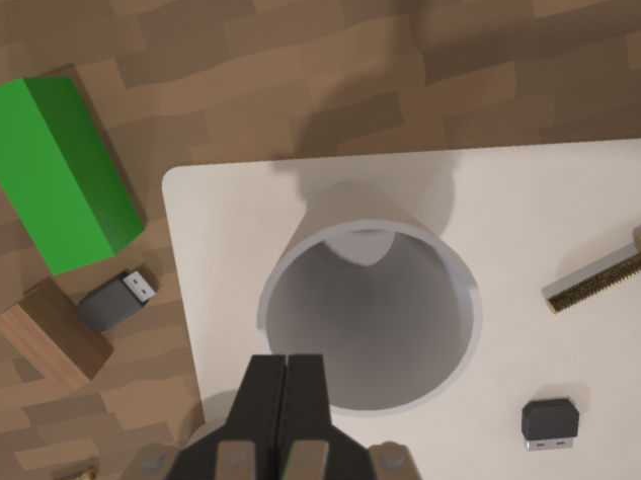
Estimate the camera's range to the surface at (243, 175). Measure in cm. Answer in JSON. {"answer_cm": 23.5}
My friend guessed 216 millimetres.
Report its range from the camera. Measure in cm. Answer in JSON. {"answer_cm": 23.5}
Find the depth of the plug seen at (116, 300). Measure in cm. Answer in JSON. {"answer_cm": 25}
